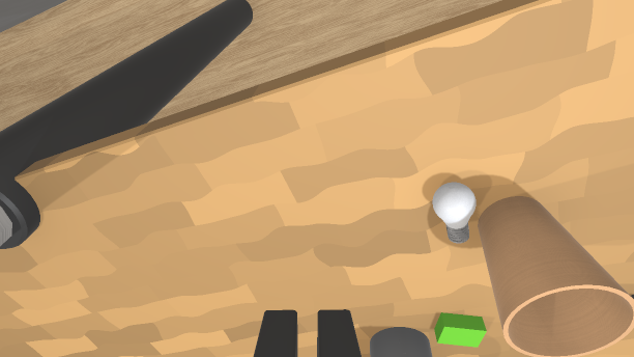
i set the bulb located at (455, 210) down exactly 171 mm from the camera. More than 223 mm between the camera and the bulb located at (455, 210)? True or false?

false

